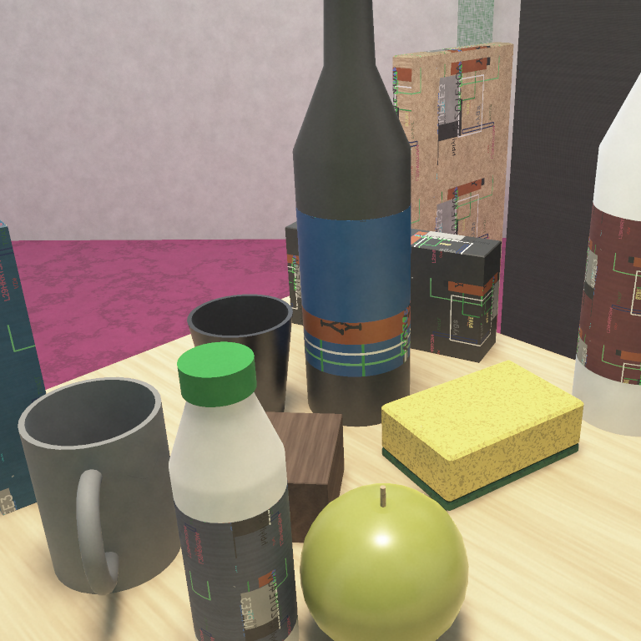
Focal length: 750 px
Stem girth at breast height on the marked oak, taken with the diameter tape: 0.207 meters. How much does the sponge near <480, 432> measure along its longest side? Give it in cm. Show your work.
Distance: about 47.8 cm
Edge pixels: (395, 465), (578, 399)
Size in the image = sqrt((578 - 395)^2 + (465 - 399)^2) = 195 px
Physical size = distance * size in the image / focal length = 47.8 * 195 / 750 = 12.4 cm
